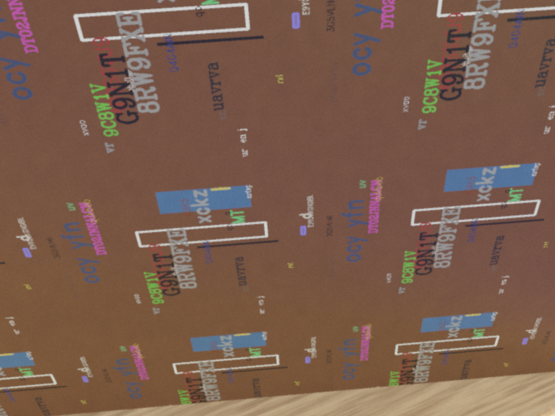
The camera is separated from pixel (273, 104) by 19 centimeters.
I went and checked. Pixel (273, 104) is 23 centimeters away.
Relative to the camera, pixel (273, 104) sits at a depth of 23 centimeters.
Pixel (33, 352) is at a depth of 32 centimeters.
